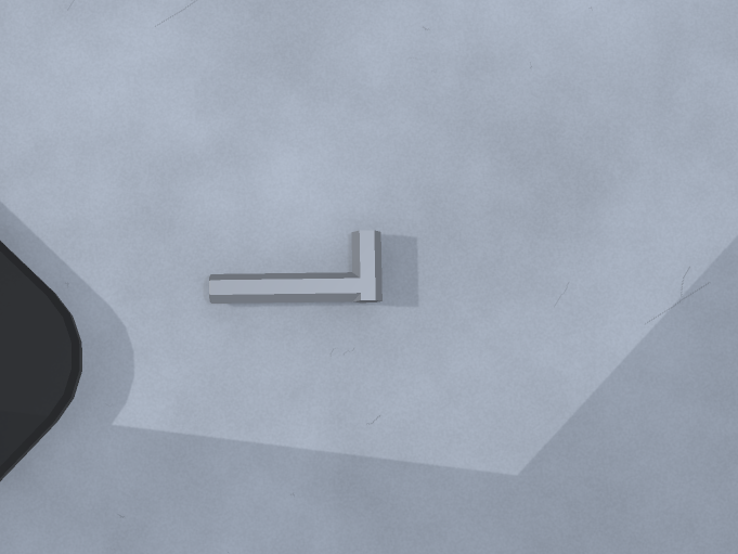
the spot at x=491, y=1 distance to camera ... 48.3 centimetres
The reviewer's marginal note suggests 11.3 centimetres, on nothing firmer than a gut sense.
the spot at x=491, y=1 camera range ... 48.3 centimetres
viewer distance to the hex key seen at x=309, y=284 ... 46.4 centimetres
